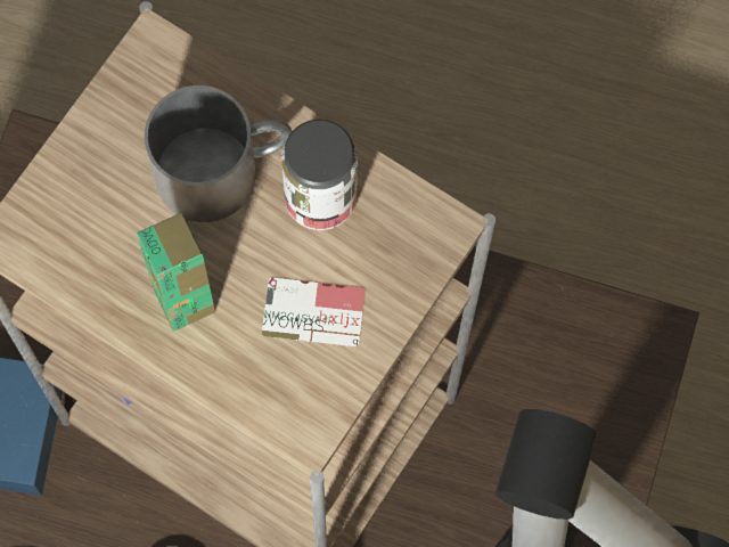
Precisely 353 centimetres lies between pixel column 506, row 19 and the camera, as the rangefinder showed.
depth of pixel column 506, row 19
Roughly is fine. 353 centimetres
